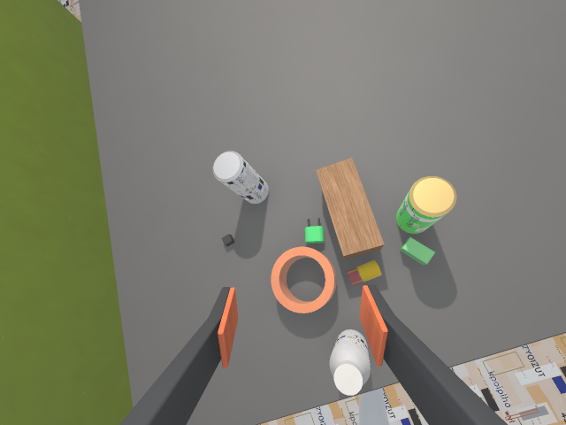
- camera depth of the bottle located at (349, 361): 29.8 cm.
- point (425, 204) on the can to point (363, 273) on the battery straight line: 15.4 cm.
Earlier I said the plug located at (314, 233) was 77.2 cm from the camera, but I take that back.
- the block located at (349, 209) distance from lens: 41.3 cm.
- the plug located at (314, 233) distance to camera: 47.3 cm.
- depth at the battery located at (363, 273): 43.1 cm.
